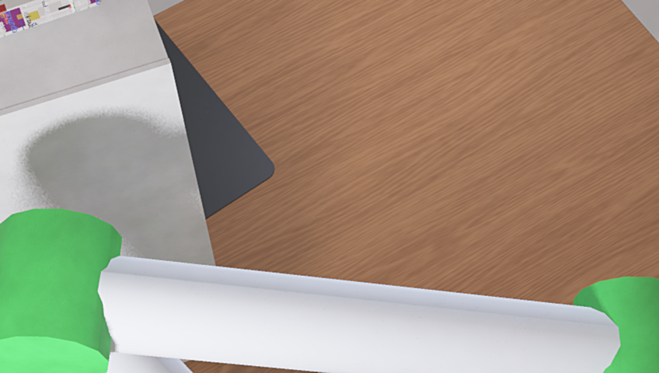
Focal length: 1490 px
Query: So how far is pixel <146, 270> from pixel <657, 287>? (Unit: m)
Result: ~0.46 m
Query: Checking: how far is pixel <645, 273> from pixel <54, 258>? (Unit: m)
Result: ~0.94 m
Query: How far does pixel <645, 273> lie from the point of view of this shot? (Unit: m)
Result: ~1.9 m
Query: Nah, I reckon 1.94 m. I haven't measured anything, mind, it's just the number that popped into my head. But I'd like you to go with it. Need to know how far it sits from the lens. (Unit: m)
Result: ~1.9 m
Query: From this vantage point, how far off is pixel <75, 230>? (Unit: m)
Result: ~1.23 m
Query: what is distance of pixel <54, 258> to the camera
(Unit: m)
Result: ~1.21 m
